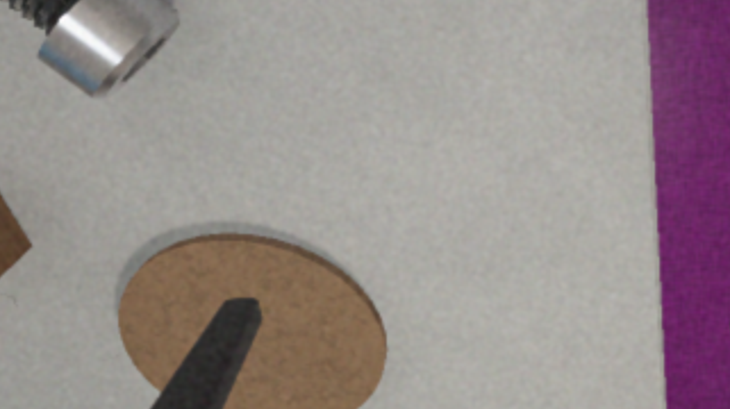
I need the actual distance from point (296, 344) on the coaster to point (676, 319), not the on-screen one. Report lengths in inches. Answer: 49.5
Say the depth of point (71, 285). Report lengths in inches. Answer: 10.2
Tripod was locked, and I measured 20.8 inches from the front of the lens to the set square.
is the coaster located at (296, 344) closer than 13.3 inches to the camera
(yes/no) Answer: Yes.
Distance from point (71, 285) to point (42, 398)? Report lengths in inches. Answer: 2.7
